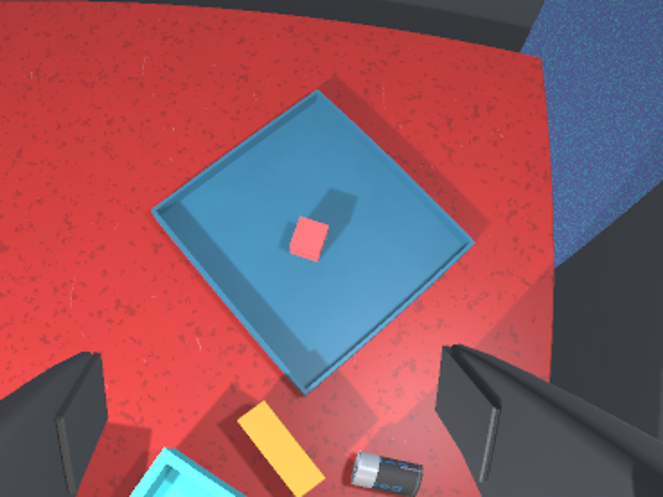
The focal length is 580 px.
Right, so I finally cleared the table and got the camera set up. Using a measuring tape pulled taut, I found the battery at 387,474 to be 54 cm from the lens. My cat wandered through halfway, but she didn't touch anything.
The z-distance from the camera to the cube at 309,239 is 61.6 cm.
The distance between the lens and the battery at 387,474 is 54 cm.
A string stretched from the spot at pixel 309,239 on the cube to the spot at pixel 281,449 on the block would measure 22.1 cm.
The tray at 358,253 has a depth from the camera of 65 cm.
